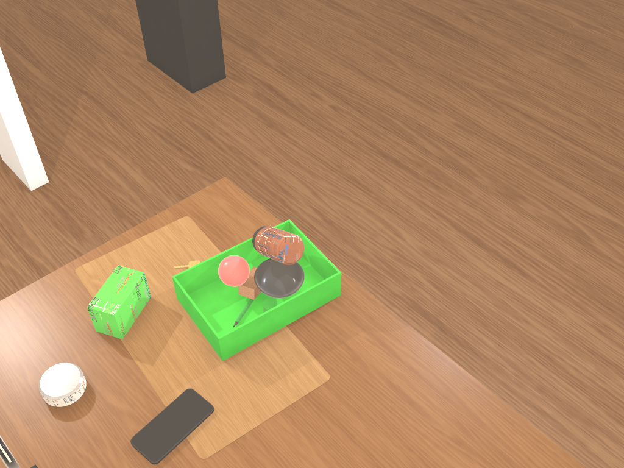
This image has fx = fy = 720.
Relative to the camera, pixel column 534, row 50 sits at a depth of 3.49 metres.
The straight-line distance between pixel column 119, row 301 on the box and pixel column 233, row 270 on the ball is 0.24 metres.
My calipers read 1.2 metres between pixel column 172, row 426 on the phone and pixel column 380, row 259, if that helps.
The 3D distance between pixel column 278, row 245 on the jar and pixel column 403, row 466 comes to 0.45 metres.
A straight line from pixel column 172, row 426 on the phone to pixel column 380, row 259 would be 1.2 metres long.
